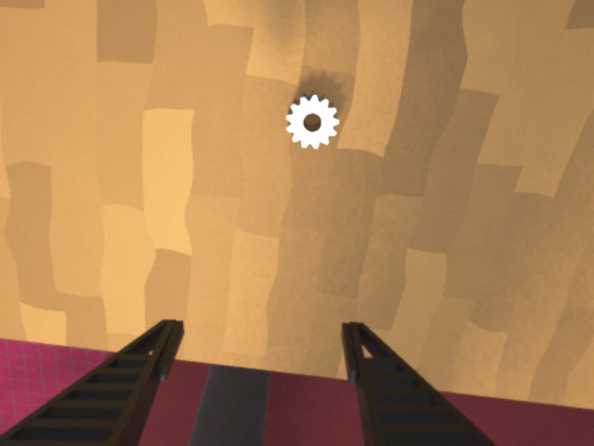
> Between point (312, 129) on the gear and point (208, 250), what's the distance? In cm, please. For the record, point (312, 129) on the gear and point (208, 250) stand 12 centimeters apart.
You said it's 12 centimeters.
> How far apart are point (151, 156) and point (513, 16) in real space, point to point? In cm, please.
It comes to 24.4 centimeters.
